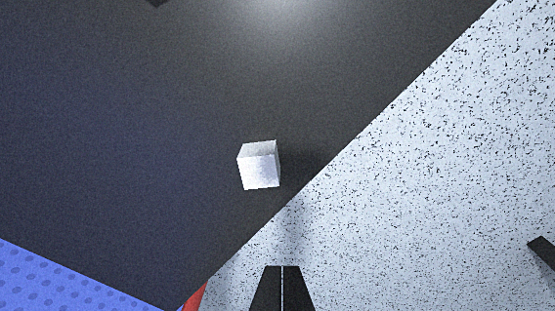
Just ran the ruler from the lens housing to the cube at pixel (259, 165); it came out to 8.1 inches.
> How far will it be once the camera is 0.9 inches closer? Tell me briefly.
That would be 7.2 inches.
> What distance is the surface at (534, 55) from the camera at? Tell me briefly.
The camera is 27.8 inches from the surface at (534, 55).
